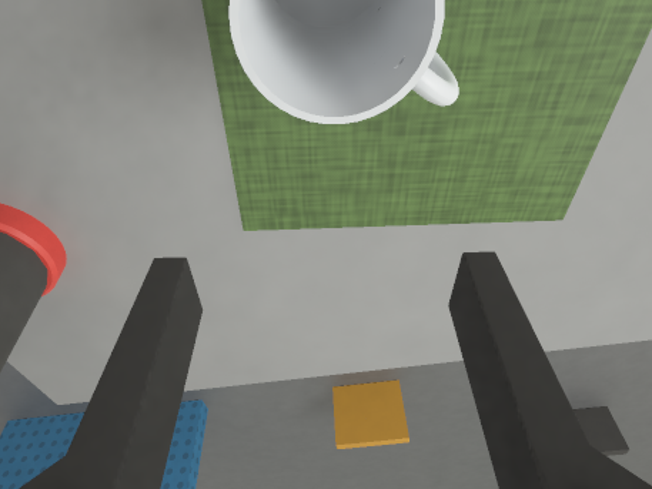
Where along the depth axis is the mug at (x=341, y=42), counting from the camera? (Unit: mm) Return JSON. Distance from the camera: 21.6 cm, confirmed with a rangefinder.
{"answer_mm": 216}
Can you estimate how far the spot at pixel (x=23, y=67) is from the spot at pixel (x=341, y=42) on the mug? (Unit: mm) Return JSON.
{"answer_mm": 176}
